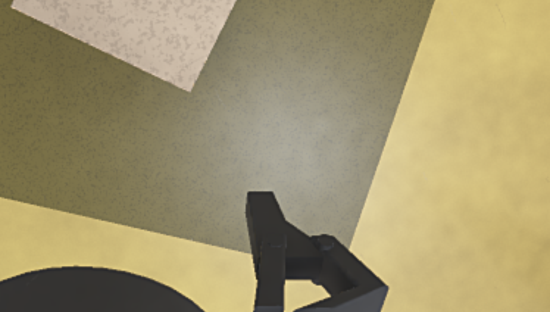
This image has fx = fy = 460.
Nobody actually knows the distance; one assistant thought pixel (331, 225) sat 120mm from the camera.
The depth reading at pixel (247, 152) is 309mm.
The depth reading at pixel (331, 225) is 340mm.
